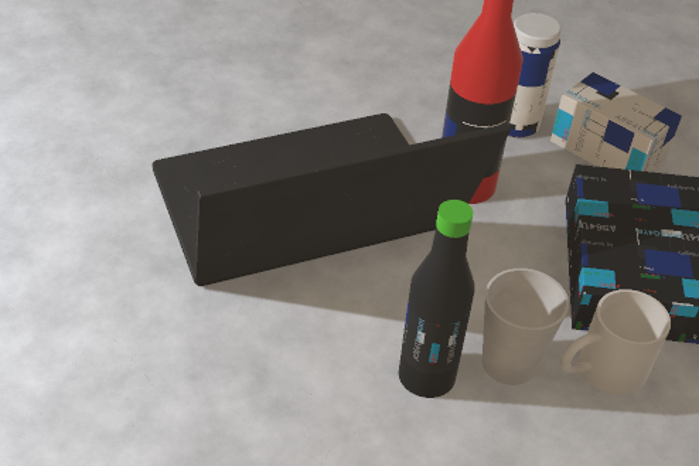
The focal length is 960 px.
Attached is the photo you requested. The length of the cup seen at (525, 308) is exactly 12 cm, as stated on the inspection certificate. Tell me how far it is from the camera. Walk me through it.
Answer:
True span: about 12.0 cm (given)
Edge pixels: (488, 375), (540, 272)
Apparent span = sqrt((540 - 488)^2 + (375 - 272)^2) = 115 px
Depth = focal length * true span / apparent span = 960 * 12.0 / 115 = 100.2 cm
